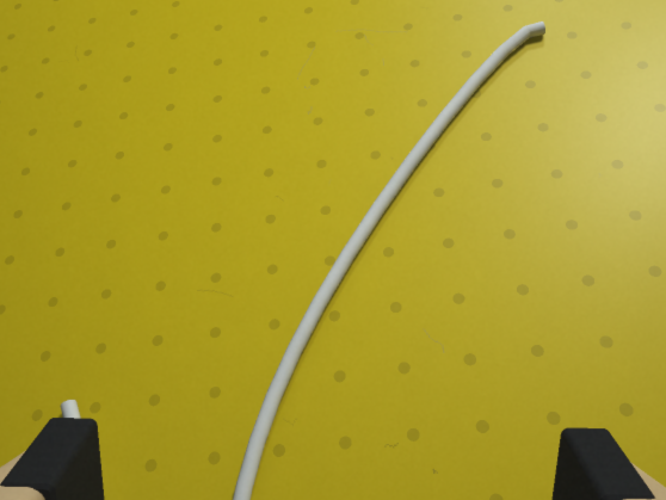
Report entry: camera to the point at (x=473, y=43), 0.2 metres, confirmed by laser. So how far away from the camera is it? The distance between the lens and the point at (x=473, y=43) is 0.2 metres.
